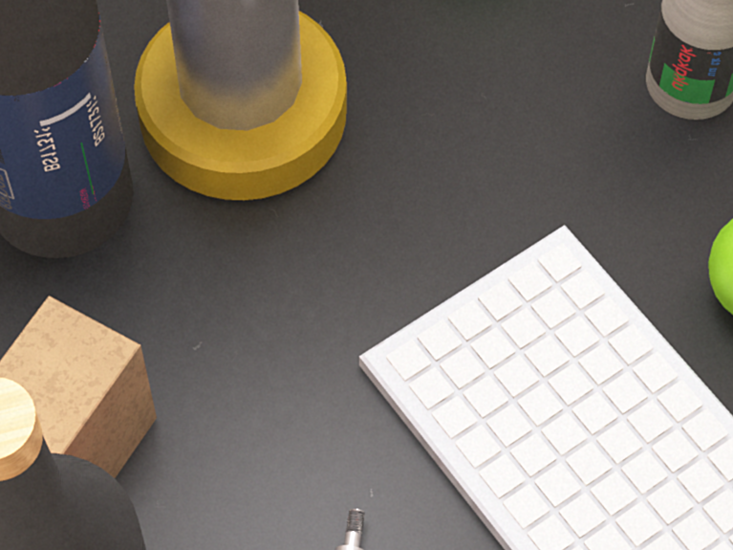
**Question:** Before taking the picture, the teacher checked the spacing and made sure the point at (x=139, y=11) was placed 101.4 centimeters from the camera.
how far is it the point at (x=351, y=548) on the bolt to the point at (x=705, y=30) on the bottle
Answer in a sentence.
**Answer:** Measured point to point, the point at (x=351, y=548) on the bolt and the point at (x=705, y=30) on the bottle are 29.4 centimeters apart.

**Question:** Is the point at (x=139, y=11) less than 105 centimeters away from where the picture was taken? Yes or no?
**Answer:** Yes

